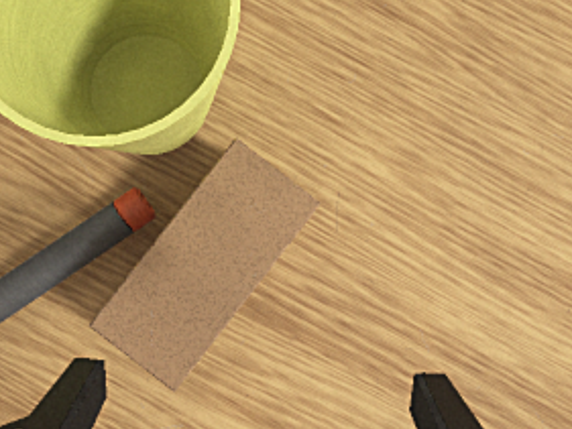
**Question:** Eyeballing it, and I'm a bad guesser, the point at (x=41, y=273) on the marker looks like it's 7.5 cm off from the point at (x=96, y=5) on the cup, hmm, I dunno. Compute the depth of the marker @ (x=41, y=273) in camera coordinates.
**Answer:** Around 25.3 cm.

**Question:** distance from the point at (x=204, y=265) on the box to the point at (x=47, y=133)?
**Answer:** Somewhere around 8.7 cm.

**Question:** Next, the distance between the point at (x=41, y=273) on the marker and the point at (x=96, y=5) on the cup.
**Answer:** I get 12.4 cm.

